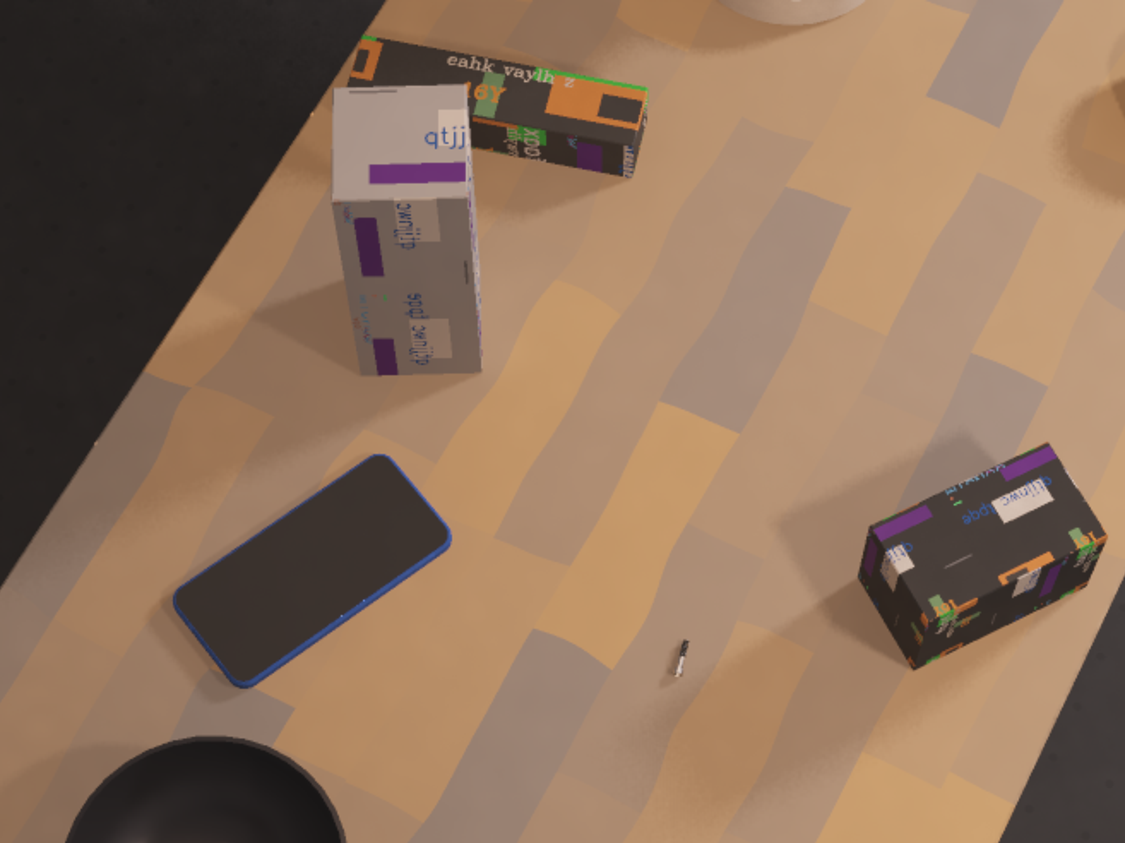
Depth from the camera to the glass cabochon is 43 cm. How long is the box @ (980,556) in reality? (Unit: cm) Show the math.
Depth ≈ 153.6 cm
Edge pixels: (876, 606), (1087, 503)
Size in the image = √((1087 - 876)² + (606 - 503)²) = 235 px
Focal length ≈ 2690 px
Actual size = depth × size in the image / focal length = 153.6 × 235 / 2690 = 13.4 cm
